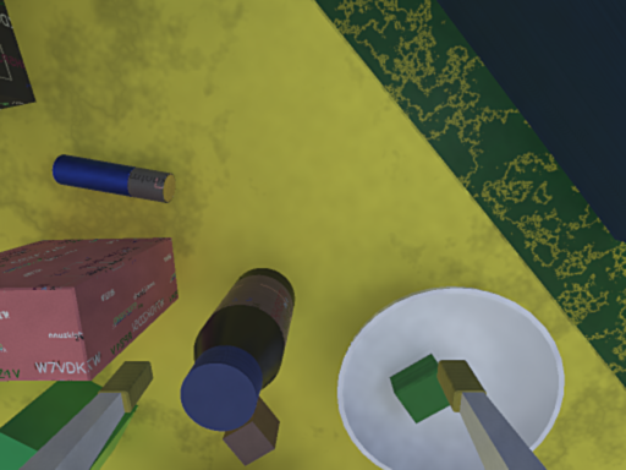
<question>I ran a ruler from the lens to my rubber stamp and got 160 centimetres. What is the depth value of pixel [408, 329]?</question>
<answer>about 23.1 centimetres</answer>
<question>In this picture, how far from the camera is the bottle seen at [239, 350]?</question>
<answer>about 14.5 centimetres</answer>
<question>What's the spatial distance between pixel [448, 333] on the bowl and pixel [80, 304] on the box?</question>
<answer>about 20.6 centimetres</answer>
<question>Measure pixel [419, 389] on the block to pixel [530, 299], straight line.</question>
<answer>about 9.2 centimetres</answer>
